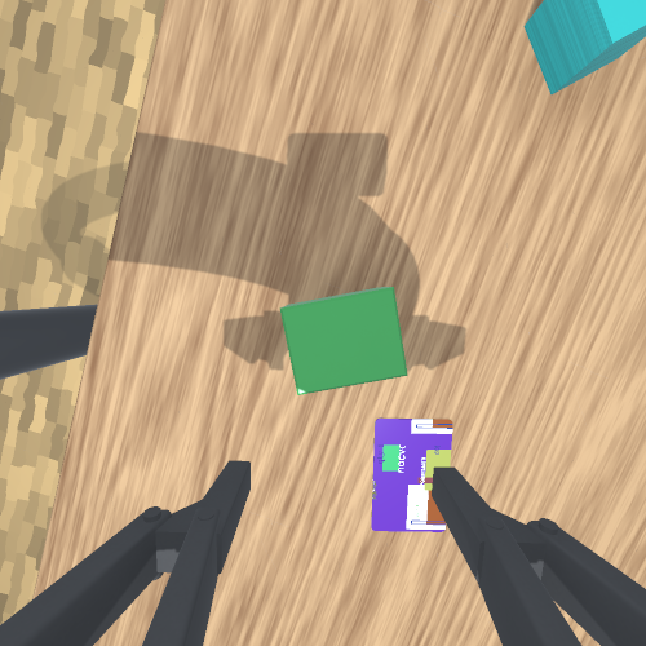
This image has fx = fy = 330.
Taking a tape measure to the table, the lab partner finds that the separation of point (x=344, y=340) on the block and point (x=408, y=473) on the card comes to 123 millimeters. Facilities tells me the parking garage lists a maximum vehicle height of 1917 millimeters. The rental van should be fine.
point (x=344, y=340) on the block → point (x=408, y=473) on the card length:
123 millimeters
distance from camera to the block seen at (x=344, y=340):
171 millimeters
